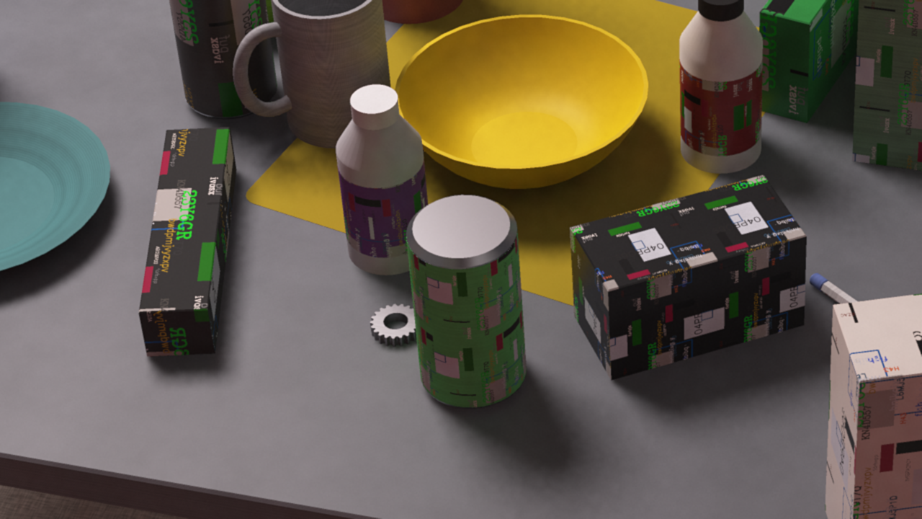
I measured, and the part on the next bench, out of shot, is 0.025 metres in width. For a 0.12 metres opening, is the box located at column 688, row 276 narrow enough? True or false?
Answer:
True
